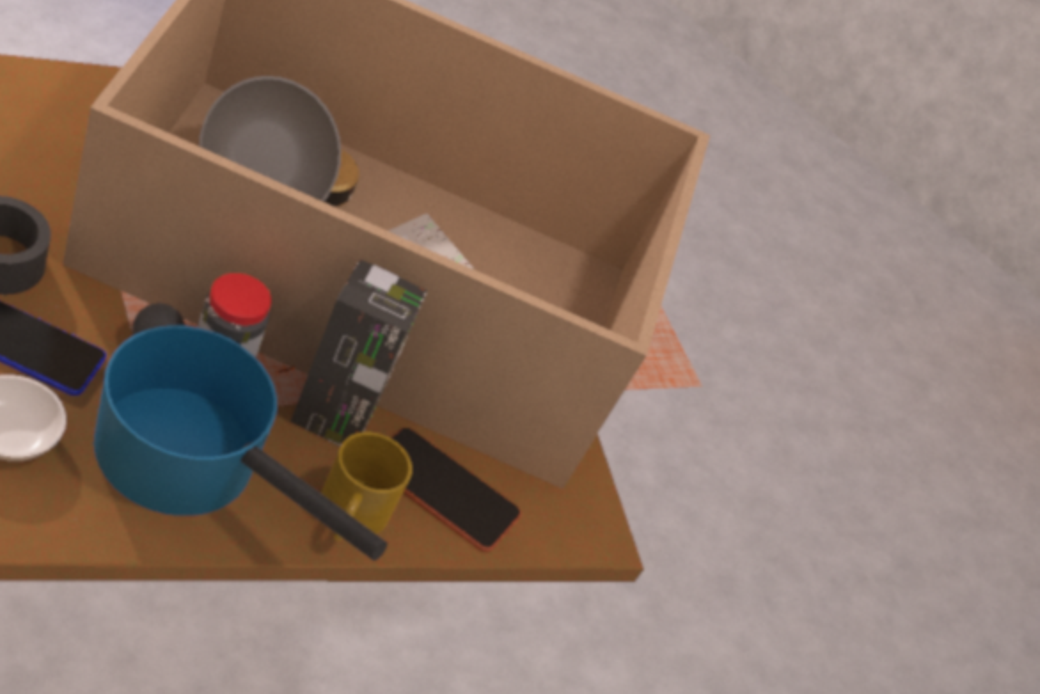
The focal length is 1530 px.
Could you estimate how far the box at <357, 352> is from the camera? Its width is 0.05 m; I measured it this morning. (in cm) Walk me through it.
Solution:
Physical size ≈ 5.0 cm (as stated)
Opposite edges: (322, 340), (391, 370)
Apparent size = sqrt((391 - 322)^2 + (370 - 340)^2) = 75 px
Depth = focal length * physical size / apparent size = 1530 * 5.0 / 75 = 102.0 cm
